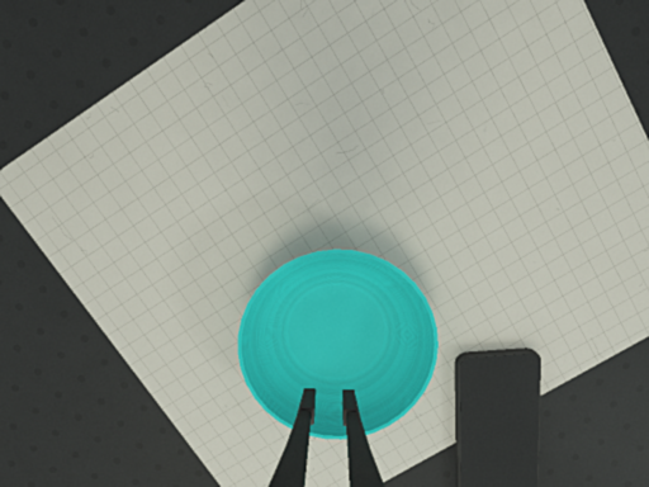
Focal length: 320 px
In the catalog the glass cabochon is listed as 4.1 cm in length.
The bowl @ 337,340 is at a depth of 26.4 cm.
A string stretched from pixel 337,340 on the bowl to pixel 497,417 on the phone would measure 15.3 cm.
